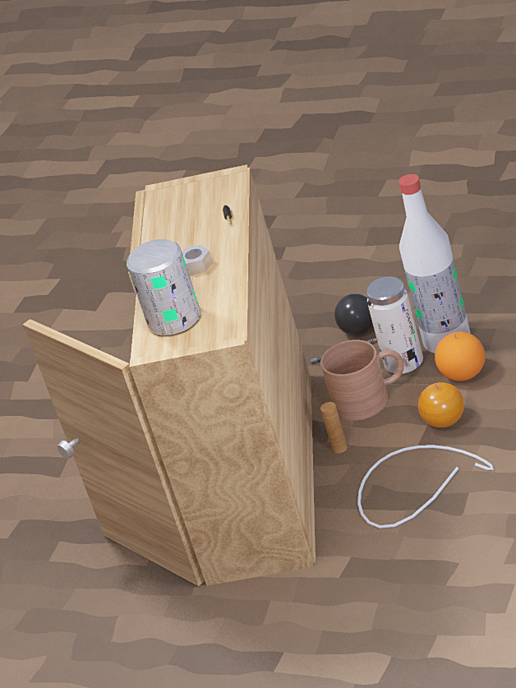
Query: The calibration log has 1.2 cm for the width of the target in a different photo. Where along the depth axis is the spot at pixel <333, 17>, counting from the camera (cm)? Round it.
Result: 429
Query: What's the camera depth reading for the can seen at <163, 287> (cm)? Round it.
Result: 278
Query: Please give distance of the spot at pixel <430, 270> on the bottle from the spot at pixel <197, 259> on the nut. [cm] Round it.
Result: 46
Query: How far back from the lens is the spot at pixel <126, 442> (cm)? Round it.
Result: 292
